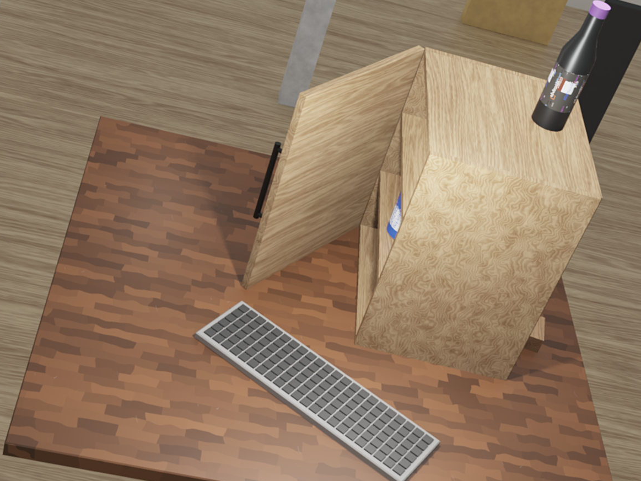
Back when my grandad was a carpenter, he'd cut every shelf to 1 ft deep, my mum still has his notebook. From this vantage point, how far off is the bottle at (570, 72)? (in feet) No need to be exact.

6 ft from the camera.

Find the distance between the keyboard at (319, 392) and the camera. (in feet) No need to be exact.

Around 6 ft.

